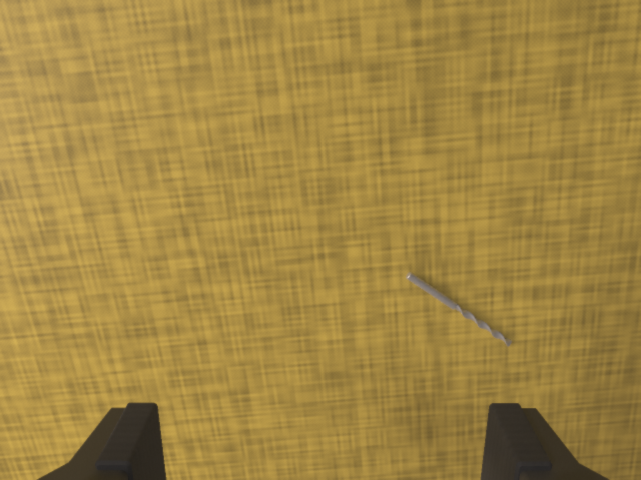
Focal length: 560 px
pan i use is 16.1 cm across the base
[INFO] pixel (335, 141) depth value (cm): 19.6
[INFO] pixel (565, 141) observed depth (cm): 19.7
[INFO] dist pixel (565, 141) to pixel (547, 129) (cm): 0.8
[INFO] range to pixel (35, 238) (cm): 20.8
